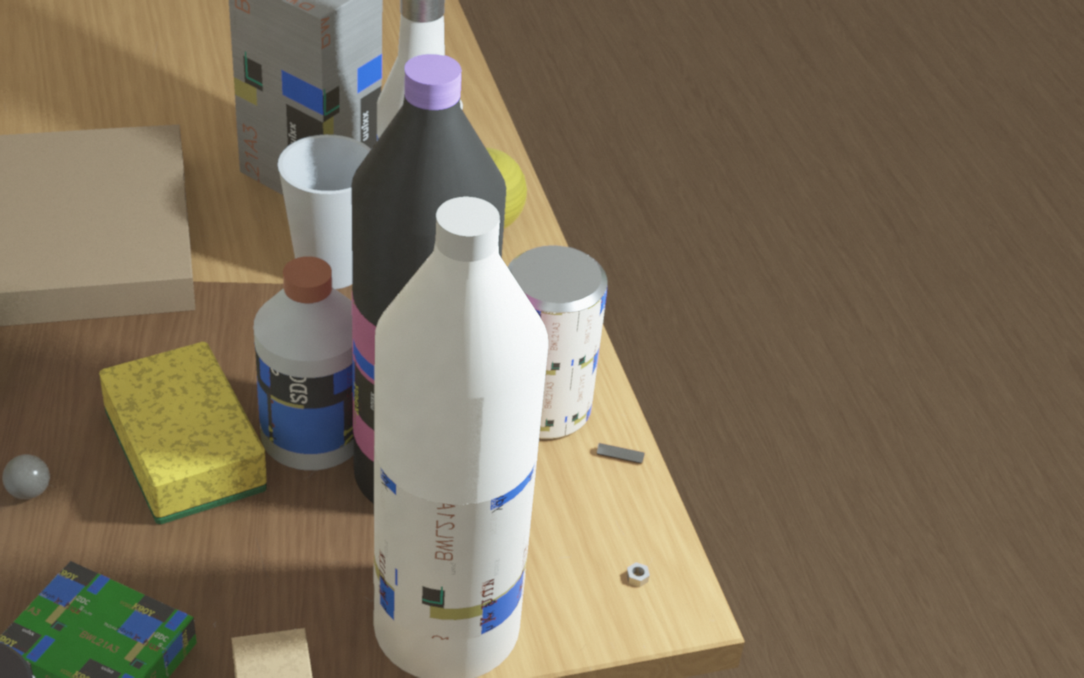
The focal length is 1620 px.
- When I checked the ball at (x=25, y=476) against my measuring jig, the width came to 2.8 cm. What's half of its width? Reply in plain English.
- It works out to 1.4 cm.
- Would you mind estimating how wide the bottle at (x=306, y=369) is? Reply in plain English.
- 6.1 cm
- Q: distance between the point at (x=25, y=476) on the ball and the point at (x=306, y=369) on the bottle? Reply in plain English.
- 19.1 cm
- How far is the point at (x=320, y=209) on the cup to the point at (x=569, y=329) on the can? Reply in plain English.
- It comes to 22.3 cm.
